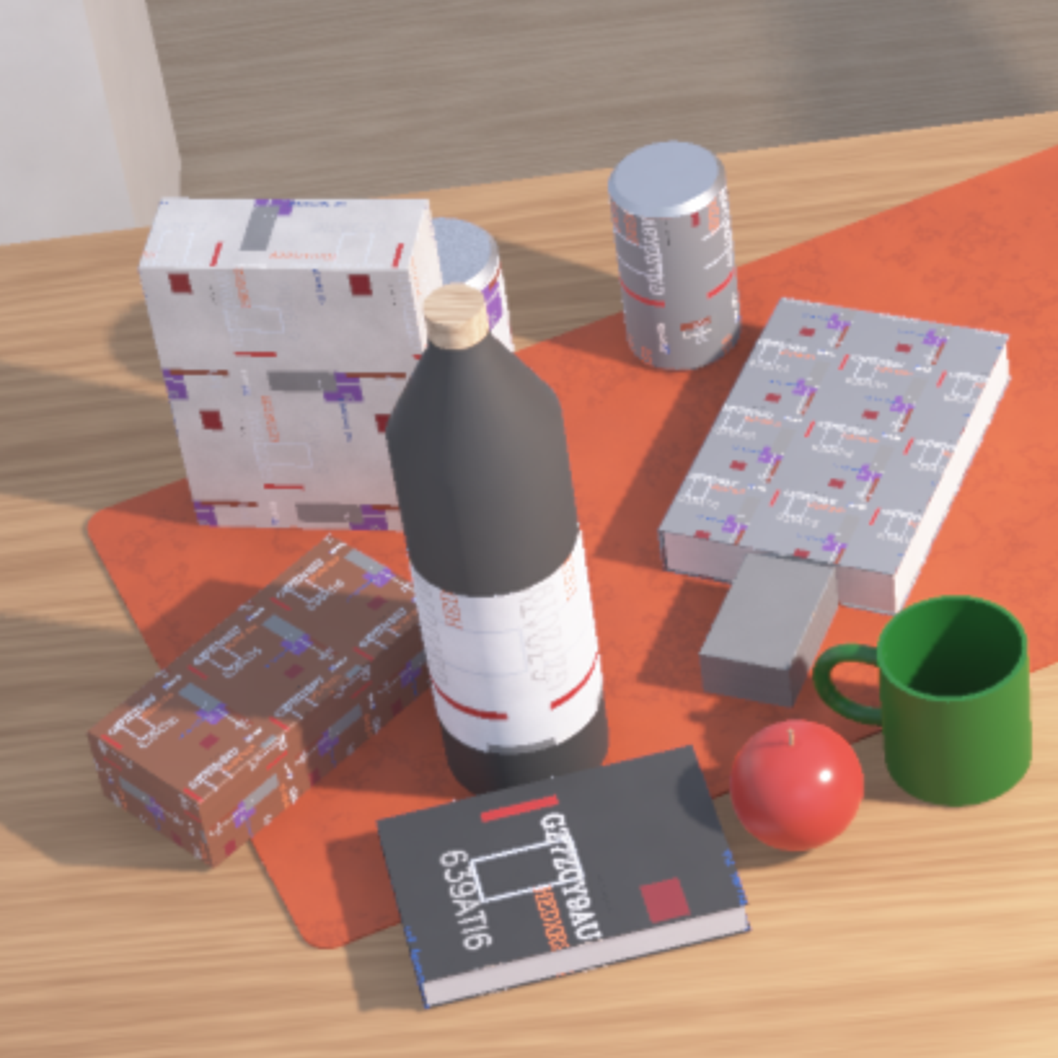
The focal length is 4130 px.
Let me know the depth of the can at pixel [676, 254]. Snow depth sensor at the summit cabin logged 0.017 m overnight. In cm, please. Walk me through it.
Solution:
True size: about 6.4 cm
Endpoints: (619, 262), (732, 249)
Size in pixels = sqrt((732 - 619)^2 + (262 - 249)^2) = 114 px
Depth = focal length * true size / size in pixels = 4130 * 6.4 / 114 = 231.9 cm
